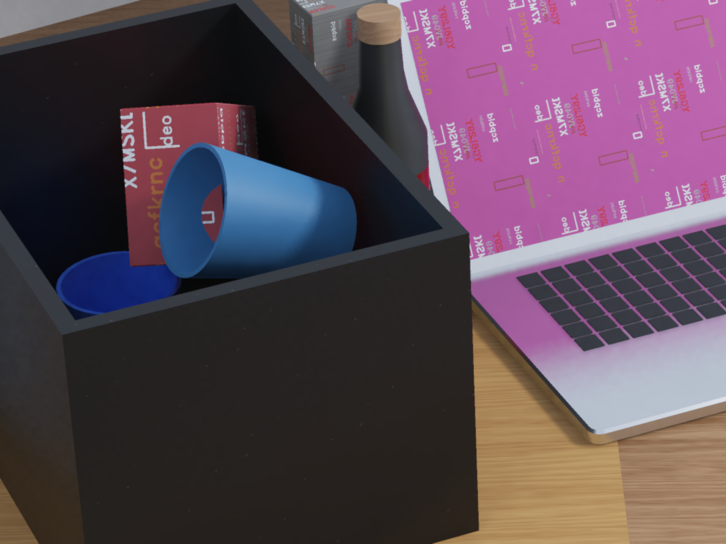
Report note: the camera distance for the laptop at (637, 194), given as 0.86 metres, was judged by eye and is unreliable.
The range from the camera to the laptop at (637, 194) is 2.38 metres.
